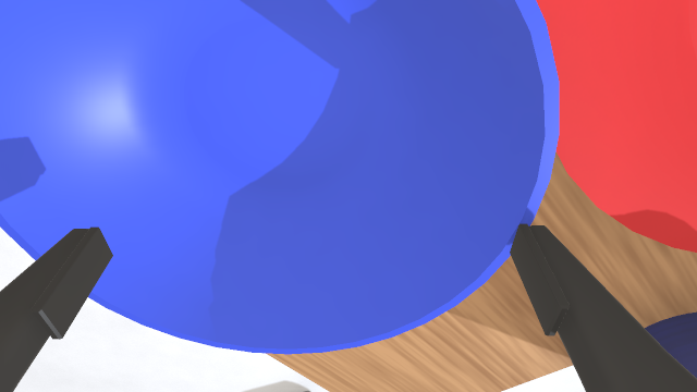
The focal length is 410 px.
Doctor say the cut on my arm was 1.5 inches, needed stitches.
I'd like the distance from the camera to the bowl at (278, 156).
6 inches
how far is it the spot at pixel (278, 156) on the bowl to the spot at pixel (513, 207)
3 inches
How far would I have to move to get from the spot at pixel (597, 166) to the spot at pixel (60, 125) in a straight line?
6 inches
